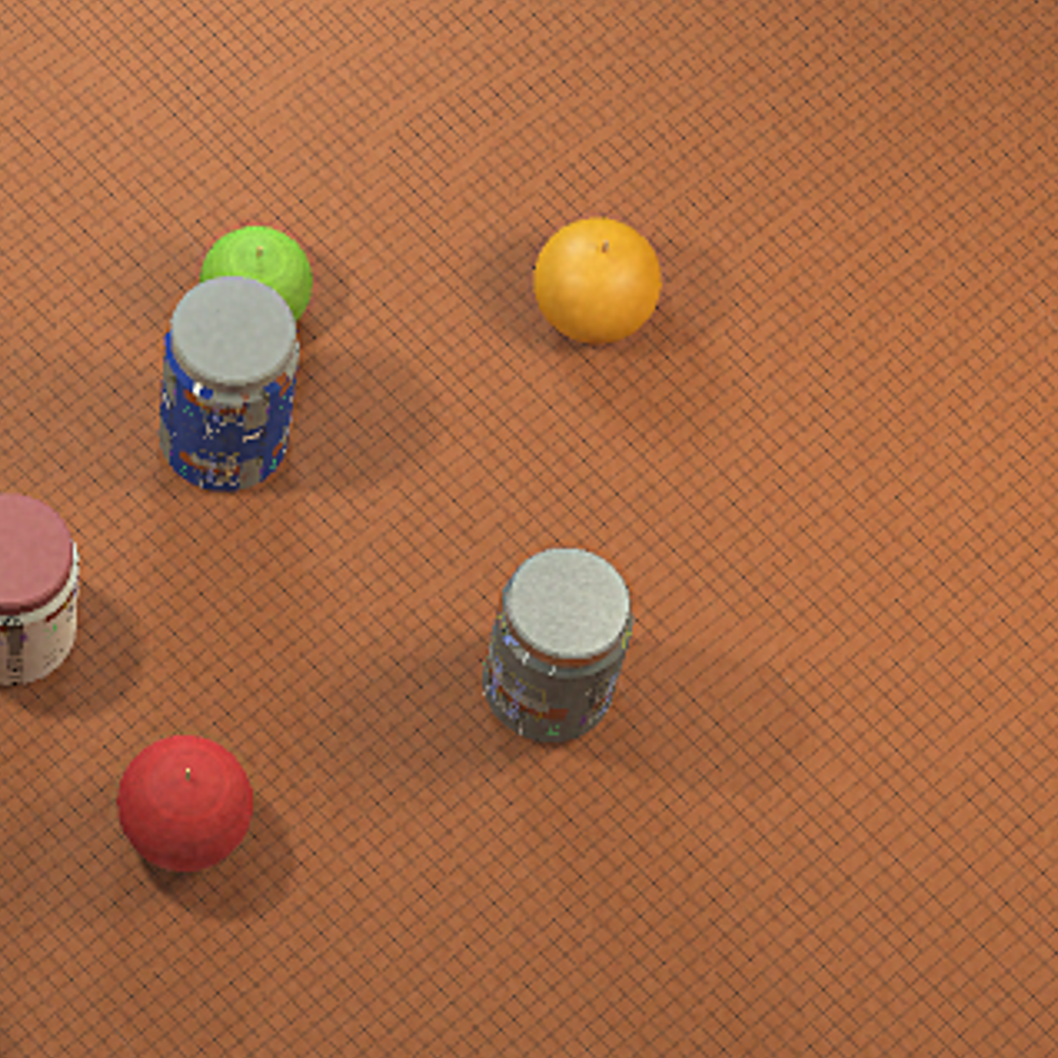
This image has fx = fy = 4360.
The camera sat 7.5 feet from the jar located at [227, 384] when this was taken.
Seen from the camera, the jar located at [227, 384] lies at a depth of 7.5 feet.
